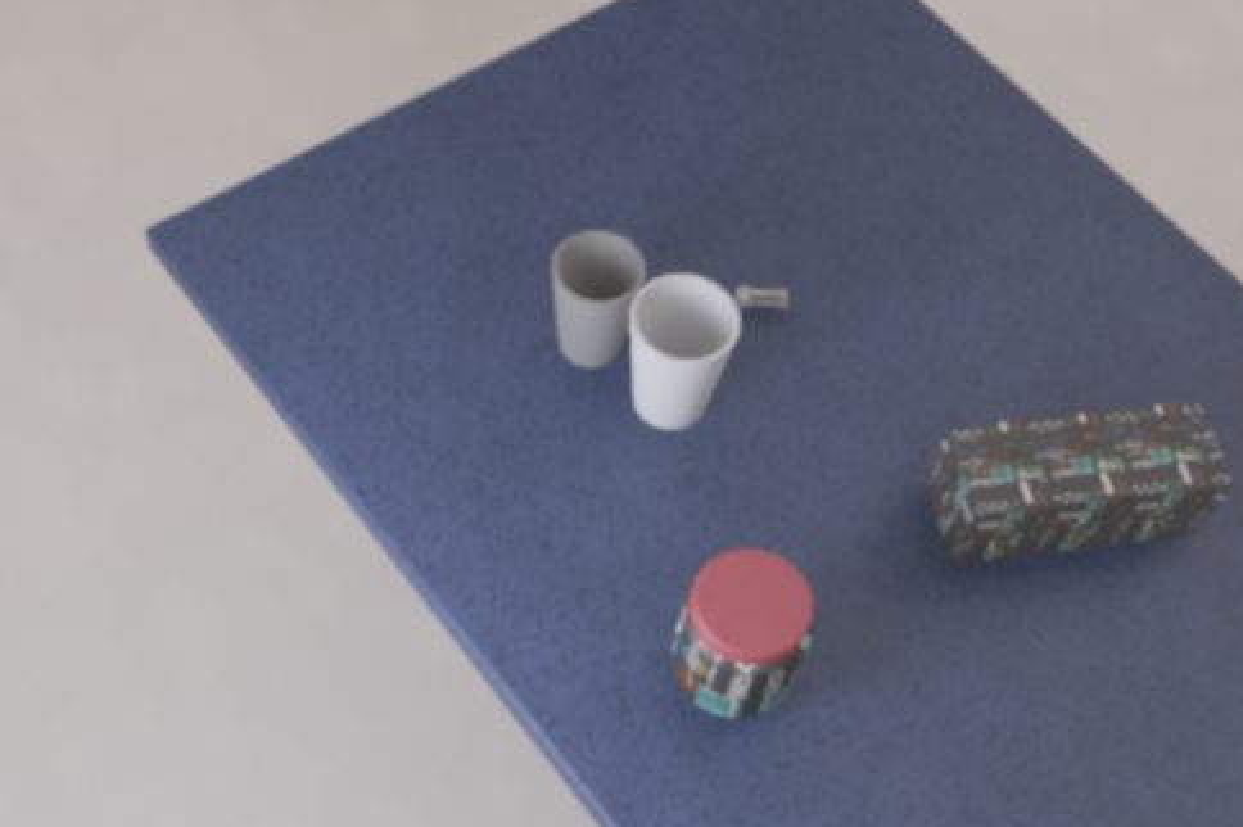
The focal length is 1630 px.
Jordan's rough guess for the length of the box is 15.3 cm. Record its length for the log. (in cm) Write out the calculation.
Depth ~ 117.7 cm
Endpoints: (930, 499), (1223, 462)
Apparent span = sqrt((1223 - 930)**2 + (499 - 462)**2) = 295 px
Actual span = depth * apparent span / focal length = 117.7 * 295 / 1630 = 21.3 cm
